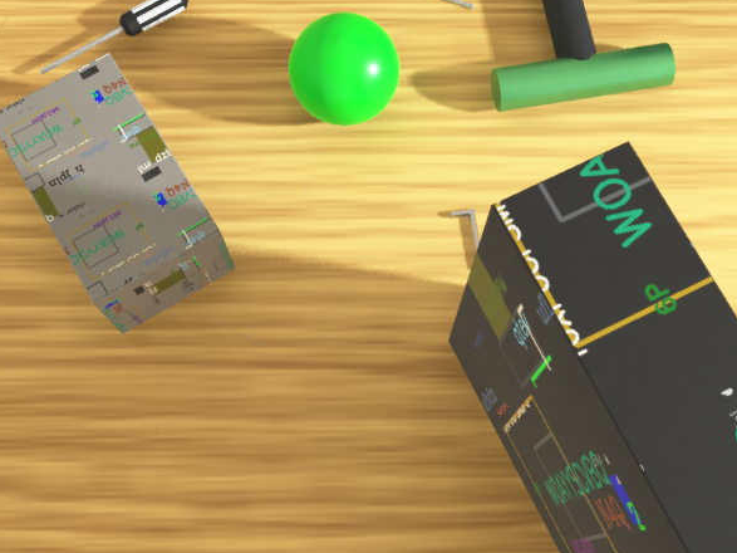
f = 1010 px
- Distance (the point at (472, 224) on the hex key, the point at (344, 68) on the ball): 4.8 inches.
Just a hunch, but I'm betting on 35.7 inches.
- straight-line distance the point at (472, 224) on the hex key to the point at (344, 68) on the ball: 4.8 inches.
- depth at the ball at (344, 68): 22.7 inches.
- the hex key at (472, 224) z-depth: 24 inches.
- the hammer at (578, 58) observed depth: 24.4 inches.
